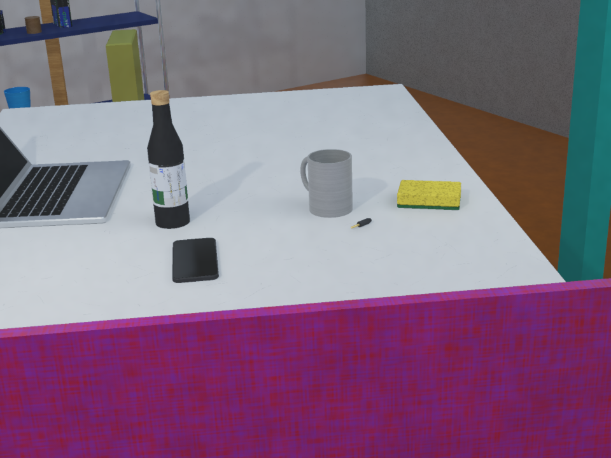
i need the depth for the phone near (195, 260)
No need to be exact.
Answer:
140 centimetres
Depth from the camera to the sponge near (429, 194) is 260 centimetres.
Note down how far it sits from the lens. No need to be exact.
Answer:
260 centimetres
